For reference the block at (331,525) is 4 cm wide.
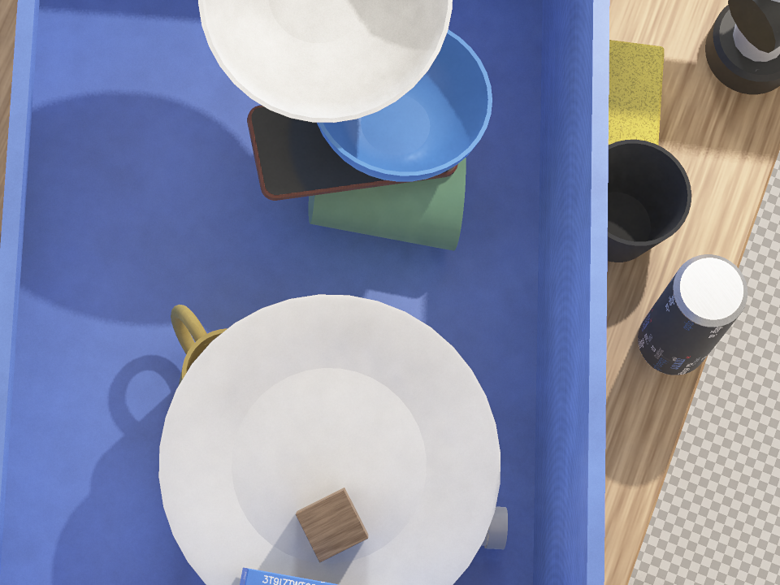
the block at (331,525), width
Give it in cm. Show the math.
Physical size = 4.0 cm, as given
There's nothing to calculate: the width is 4.0 cm.
